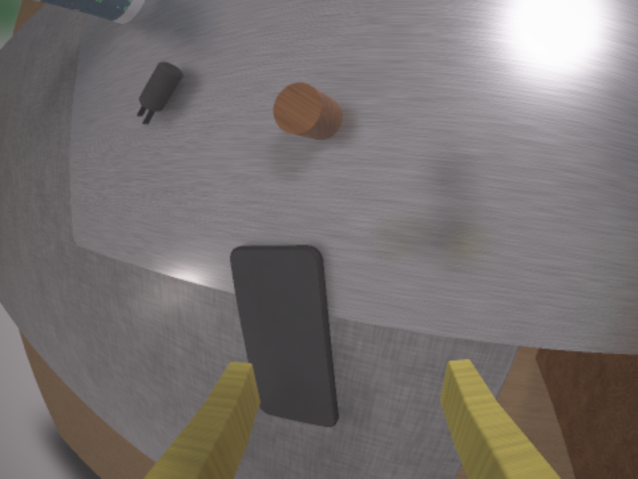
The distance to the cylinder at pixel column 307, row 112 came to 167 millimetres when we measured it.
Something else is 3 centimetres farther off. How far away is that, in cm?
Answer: 19.7 centimetres
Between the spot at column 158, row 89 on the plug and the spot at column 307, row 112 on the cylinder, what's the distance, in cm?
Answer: 14.8 centimetres
